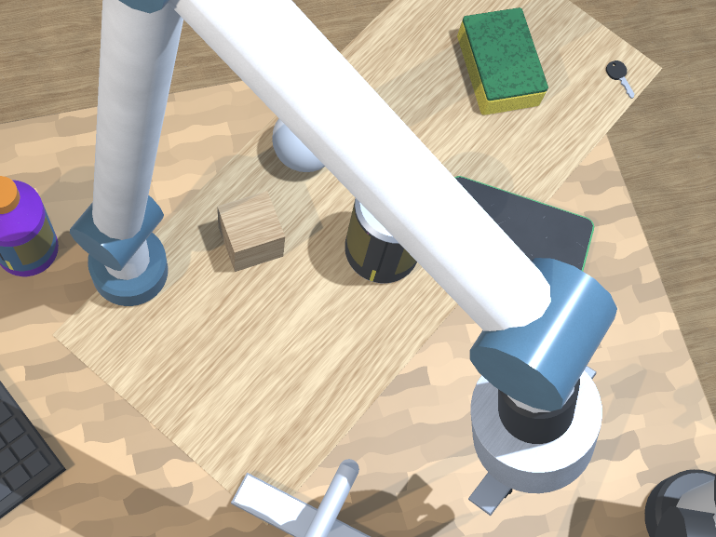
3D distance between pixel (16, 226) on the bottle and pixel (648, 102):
61.4 inches
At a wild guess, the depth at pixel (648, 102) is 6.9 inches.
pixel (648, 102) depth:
85.5 inches
